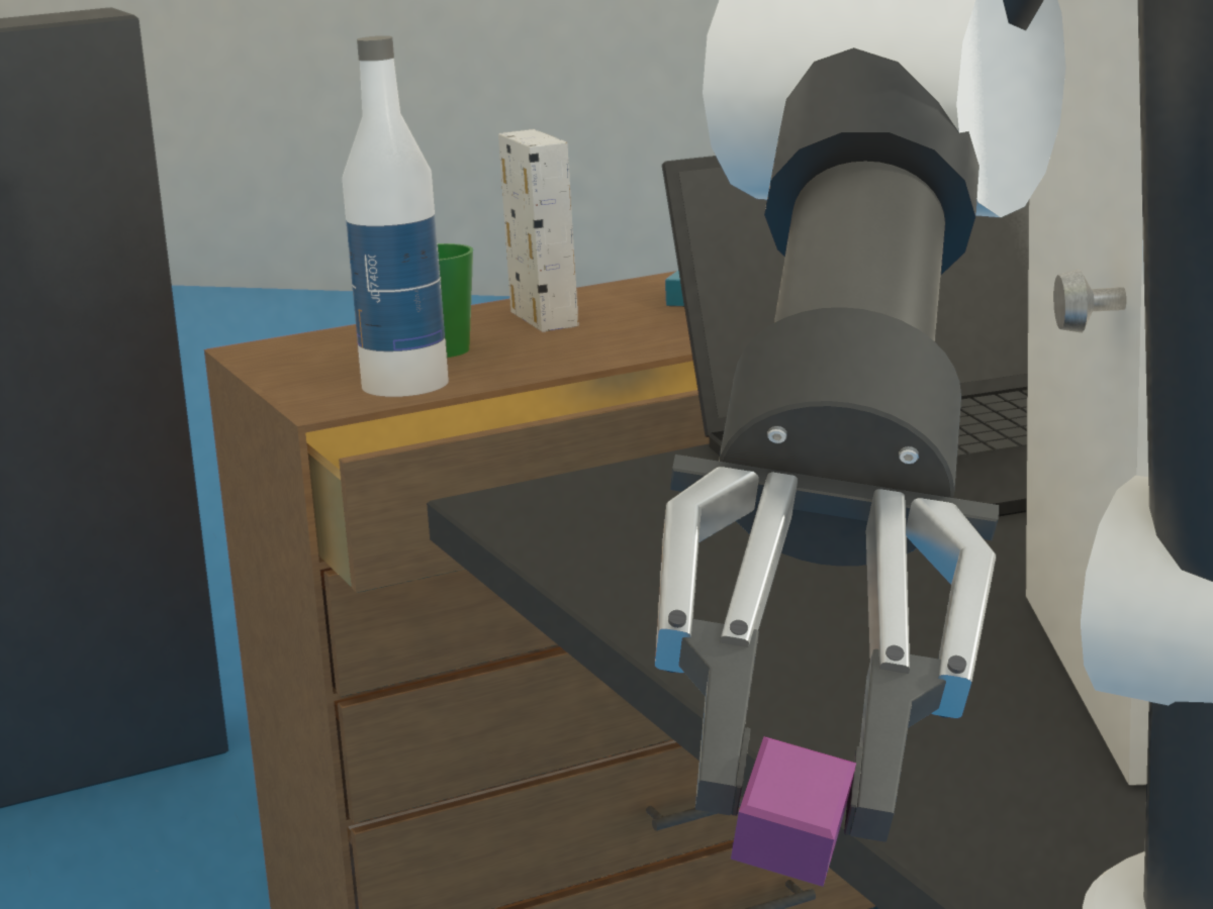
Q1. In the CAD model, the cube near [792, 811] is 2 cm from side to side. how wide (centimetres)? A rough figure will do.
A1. 2 cm.

